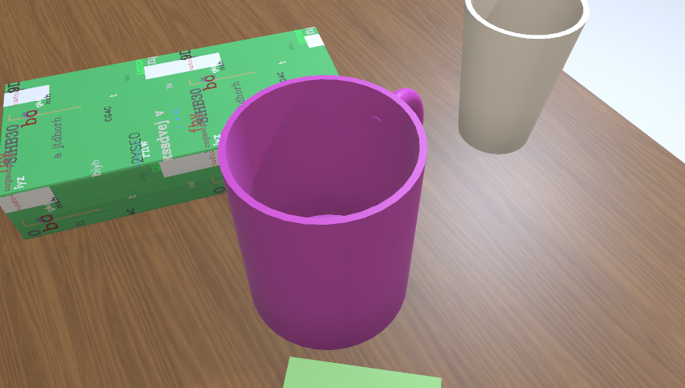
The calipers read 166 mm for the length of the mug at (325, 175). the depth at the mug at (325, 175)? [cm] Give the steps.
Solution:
Actual span: about 16.6 cm (your figure)
Opposite edges: (293, 343), (333, 75)
Apparent span = sqrt((333 - 293)^2 + (343 - 75)^2) = 271 px
Focal length: about 590 px
Depth = focal length * actual span / apparent span = 590 * 16.6 / 271 = 36.1 cm
